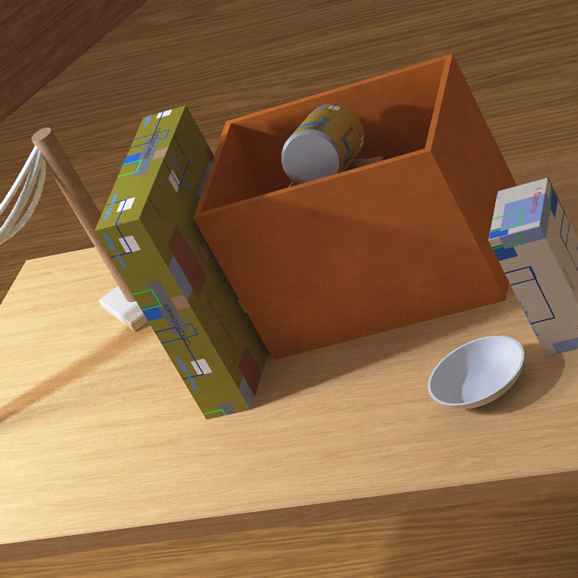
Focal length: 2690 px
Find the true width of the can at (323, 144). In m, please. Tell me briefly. The width of the can at (323, 144) is 0.07 metres.
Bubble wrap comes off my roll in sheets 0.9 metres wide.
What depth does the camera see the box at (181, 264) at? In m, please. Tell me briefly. The box at (181, 264) has a depth from the camera of 3.07 metres.
